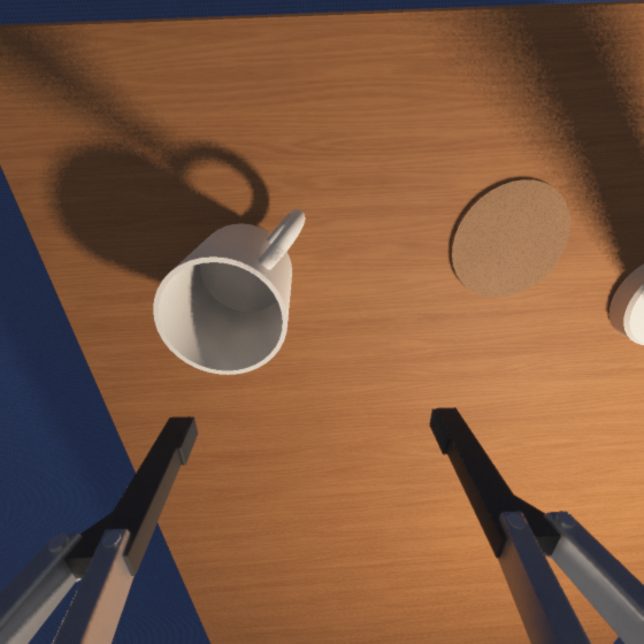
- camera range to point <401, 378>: 14 inches
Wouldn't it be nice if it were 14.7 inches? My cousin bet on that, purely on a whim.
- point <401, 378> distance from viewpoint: 14 inches
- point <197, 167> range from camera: 10 inches
